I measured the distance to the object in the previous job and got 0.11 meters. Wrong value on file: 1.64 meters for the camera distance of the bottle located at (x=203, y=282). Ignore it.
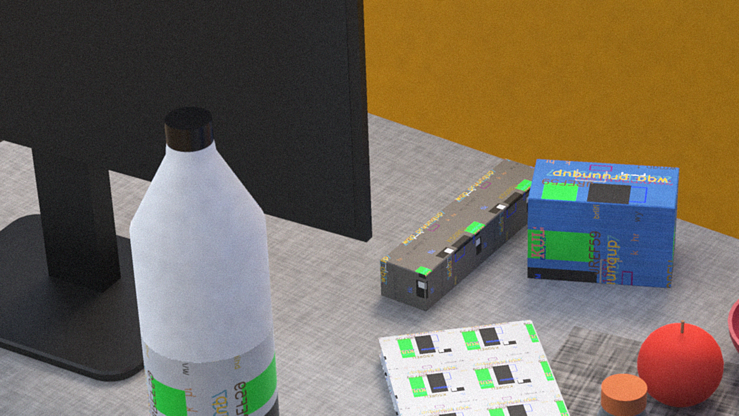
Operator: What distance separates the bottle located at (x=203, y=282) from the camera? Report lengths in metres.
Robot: 1.3
